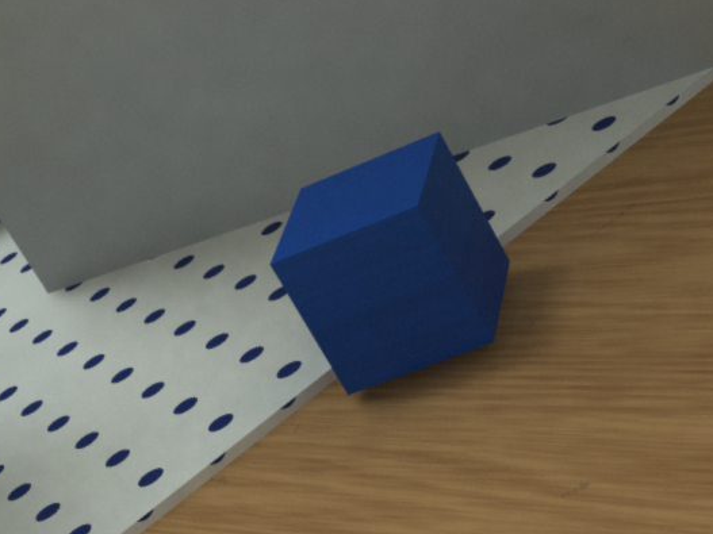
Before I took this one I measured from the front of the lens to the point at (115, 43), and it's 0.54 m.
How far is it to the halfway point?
0.27 m

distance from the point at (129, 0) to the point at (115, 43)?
0.014 m

